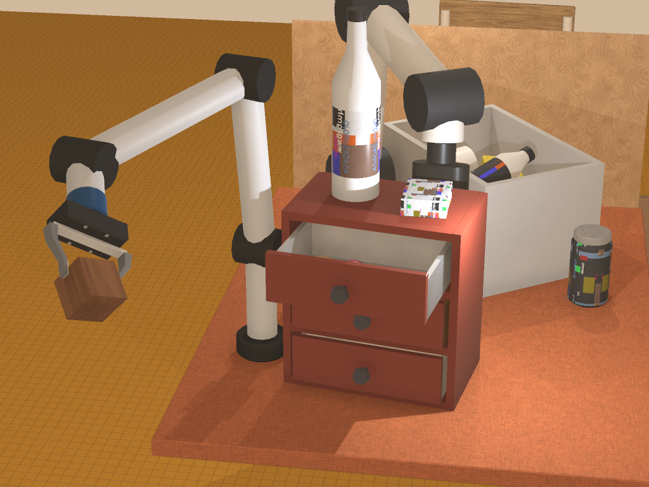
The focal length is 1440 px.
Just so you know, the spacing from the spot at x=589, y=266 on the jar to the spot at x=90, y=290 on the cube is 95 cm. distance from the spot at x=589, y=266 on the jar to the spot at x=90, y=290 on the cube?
95 cm
